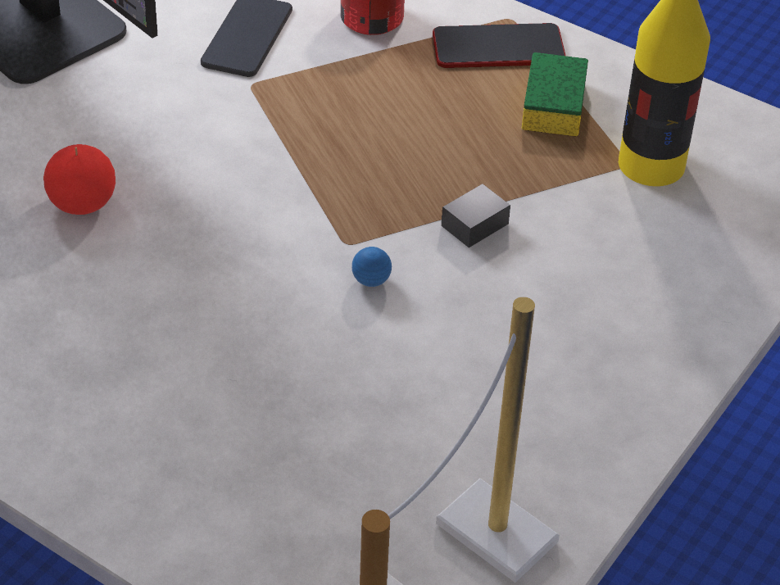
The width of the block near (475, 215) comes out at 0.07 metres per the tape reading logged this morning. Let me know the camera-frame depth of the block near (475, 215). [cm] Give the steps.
Actual span = 7.0 cm, as given
Edges: (448, 231), (502, 199)
Span in pixels = √((502 − 448)² + (231 − 199)²) = 63 px
Focal length ≈ 1790 px
Distance from the camera = focal length × actual span ÷ span in pixels = 1790 × 7.0 ÷ 63 = 198.9 cm
